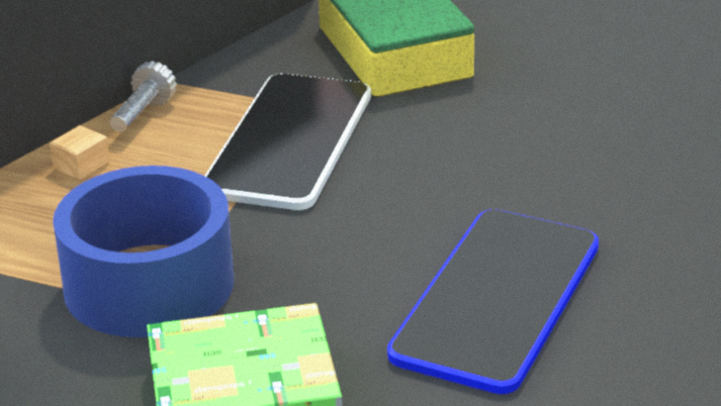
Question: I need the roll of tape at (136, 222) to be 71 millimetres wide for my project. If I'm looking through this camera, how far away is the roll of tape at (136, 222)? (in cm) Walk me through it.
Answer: True size: about 9.1 cm
Edge pixels: (59, 263), (231, 238)
Size in the image = sqrt((231 - 59)^2 + (263 - 238)^2) = 174 px
Focal length: about 1630 px
Depth = focal length * true size / size in the image = 1630 * 9.1 / 174 = 85.2 cm
